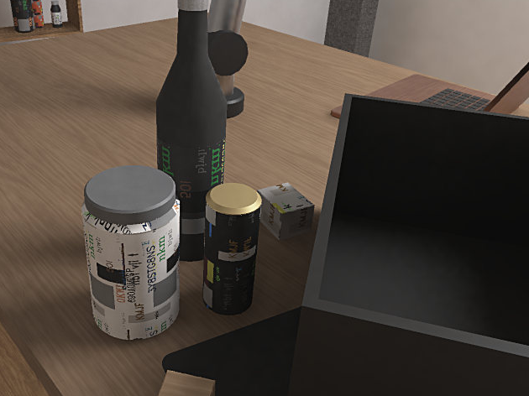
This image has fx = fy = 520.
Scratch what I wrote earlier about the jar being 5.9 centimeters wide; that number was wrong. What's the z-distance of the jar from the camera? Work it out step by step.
Physical span ≈ 8.3 cm
Opposite edges: (86, 252), (179, 252)
Span in the image = 179 - 86 = 93 px
Depth = focal length × physical span / span in the image = 520 × 8.3 / 93 = 46.4 cm
